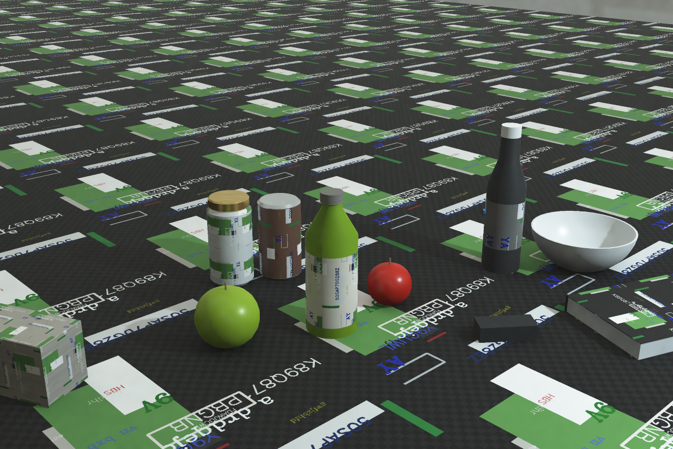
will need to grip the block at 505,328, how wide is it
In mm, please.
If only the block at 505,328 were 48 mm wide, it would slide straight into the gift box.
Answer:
around 35 mm
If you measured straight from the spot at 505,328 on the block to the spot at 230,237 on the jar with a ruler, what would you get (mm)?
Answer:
around 412 mm
